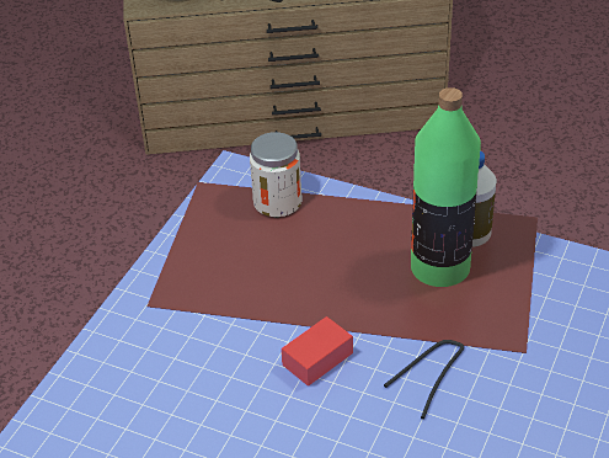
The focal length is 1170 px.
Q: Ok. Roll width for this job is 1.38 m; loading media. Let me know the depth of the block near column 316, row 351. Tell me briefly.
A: The block near column 316, row 351 is at a depth of 1.57 m.
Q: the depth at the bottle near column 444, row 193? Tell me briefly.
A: The depth of the bottle near column 444, row 193 is 1.58 m.
